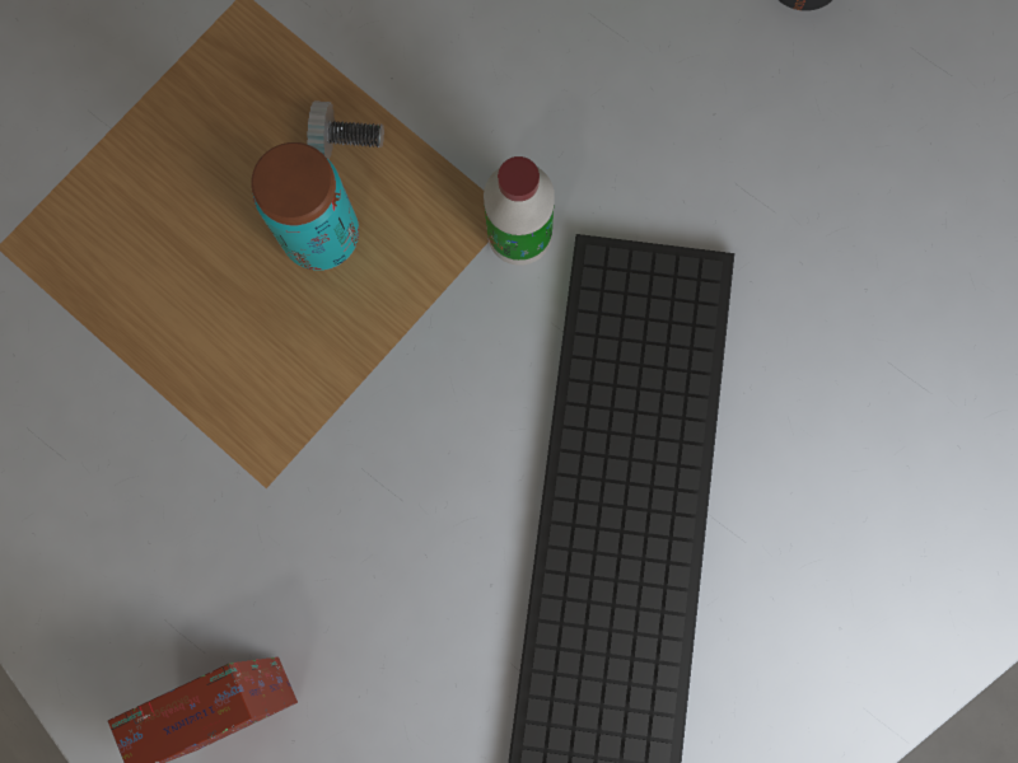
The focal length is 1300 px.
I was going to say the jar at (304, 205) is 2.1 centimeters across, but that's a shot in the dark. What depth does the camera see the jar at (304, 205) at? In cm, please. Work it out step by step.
True size ≈ 6.3 cm
Opposite edges: (269, 229), (341, 183)
Apparent size = sqrt((341 - 269)^2 + (229 - 183)^2) = 85 px
Depth = focal length * true size / apparent size = 1300 * 6.3 / 85 = 96.4 cm
